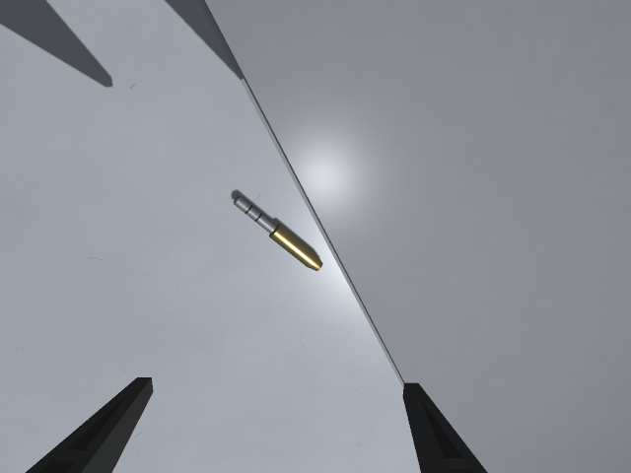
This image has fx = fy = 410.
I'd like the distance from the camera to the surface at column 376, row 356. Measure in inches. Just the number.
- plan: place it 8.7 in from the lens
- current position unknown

11.8

